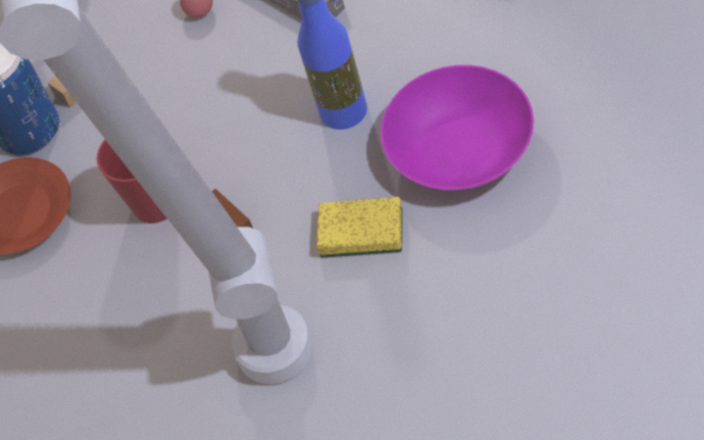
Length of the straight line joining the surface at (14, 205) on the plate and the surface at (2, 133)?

9 centimeters.

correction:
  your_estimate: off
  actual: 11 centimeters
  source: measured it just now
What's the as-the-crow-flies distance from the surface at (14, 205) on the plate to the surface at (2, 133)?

11 centimeters.

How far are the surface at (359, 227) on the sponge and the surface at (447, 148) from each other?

19 centimeters.

